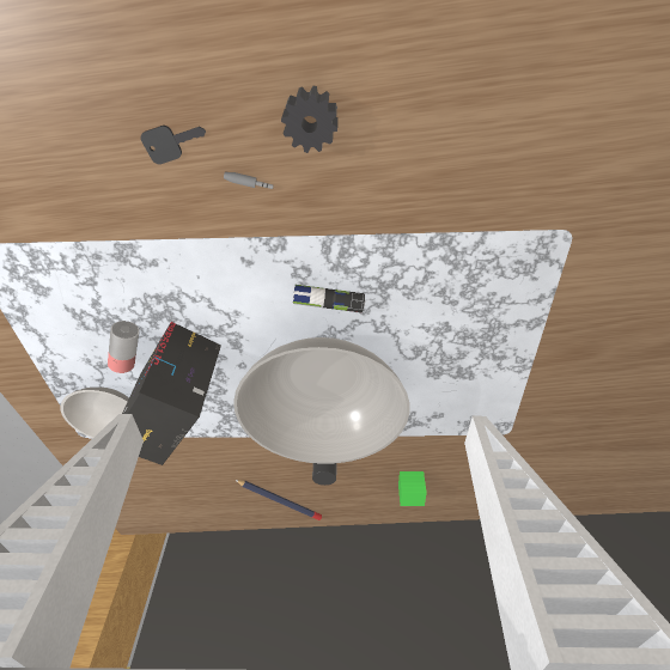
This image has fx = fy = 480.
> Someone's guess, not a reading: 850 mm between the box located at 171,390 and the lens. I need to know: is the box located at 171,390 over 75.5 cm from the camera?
No
